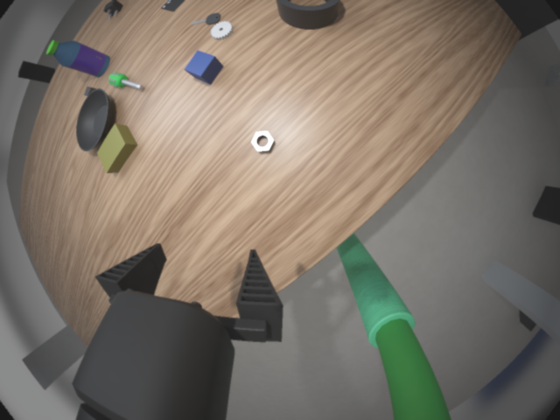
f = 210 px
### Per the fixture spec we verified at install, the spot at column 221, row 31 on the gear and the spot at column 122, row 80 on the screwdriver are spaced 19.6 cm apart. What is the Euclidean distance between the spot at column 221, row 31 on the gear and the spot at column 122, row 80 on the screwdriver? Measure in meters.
0.196 m.

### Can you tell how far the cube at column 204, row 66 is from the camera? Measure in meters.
Around 0.215 m.

